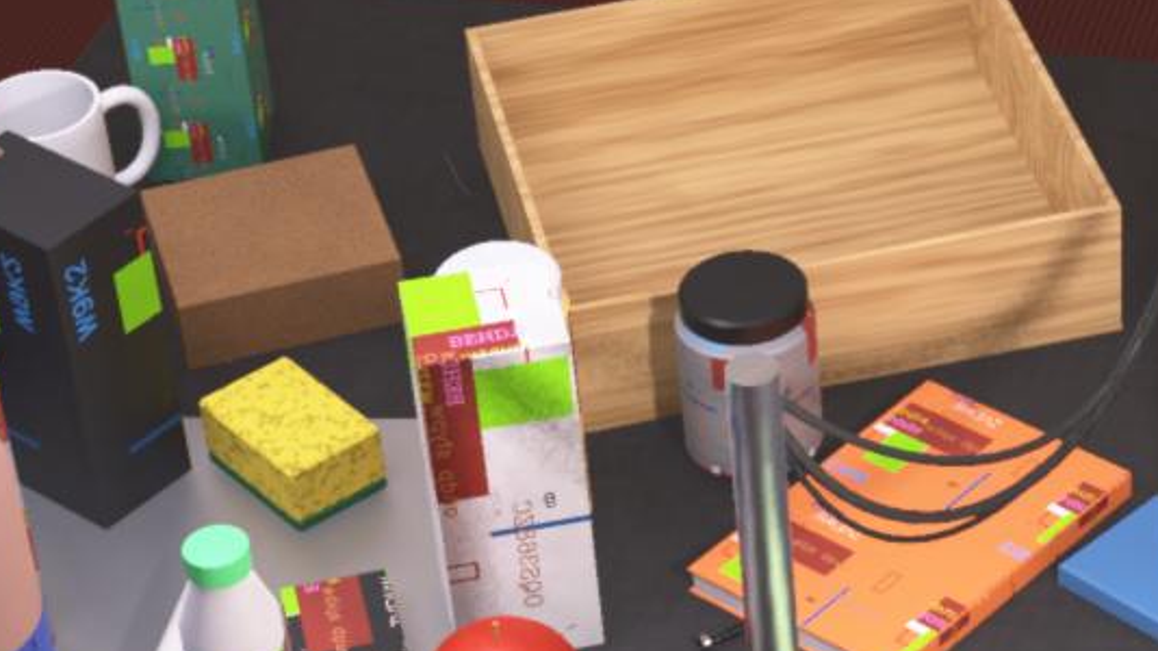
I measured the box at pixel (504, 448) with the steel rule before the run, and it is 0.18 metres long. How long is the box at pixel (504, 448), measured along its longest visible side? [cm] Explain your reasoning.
Real size ≈ 18.0 cm (given)
No estimate is needed, so the answer is 18.0 cm.
